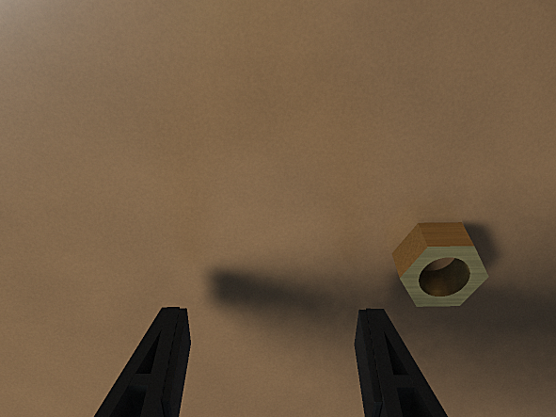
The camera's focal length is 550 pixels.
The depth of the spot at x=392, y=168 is 13 centimetres.
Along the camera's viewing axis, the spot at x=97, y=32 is 11 centimetres out.
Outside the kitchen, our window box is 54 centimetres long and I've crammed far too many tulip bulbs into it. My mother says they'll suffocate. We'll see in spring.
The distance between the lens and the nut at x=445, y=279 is 14 centimetres.
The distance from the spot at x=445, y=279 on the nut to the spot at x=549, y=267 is 3 centimetres.
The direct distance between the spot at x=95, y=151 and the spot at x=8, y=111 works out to 2 centimetres.
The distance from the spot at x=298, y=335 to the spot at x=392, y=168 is 6 centimetres.
